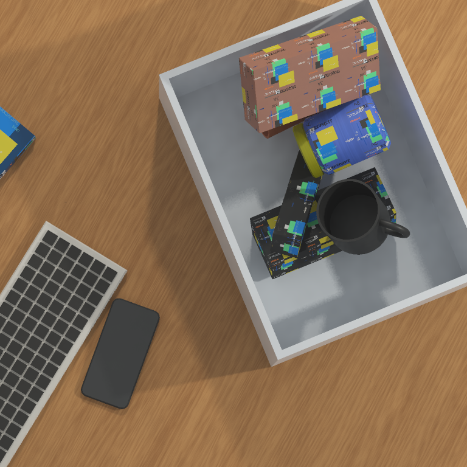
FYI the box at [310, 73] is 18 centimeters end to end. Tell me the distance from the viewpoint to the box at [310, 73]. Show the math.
Actual size = 18.0 cm (your figure)
Opposite edges: (242, 97), (377, 51)
Apparent size = sqrt((377 - 242)^2 + (97 - 51)^2) = 143 px
Focal length ≈ 2140 px
Distance from the camera = focal length * actual size / apparent size = 2140 * 18.0 / 143 = 269.4 cm
